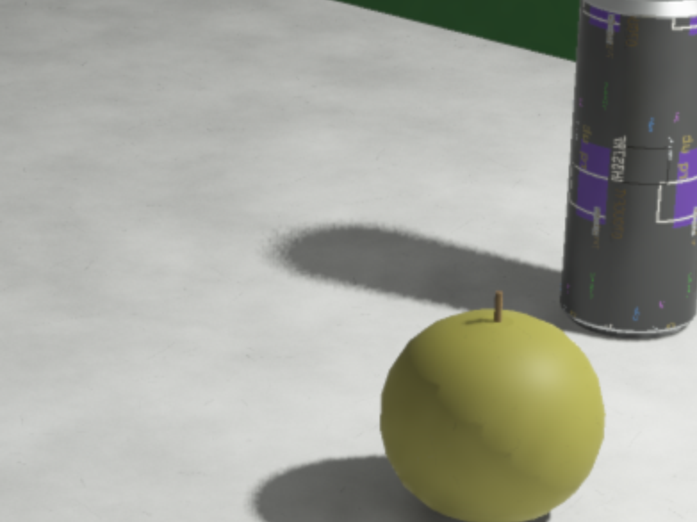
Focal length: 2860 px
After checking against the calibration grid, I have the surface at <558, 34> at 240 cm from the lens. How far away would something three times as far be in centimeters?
720

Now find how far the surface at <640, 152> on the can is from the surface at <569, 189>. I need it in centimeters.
4

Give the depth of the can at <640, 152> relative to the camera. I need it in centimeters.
106

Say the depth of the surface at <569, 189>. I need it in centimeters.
109

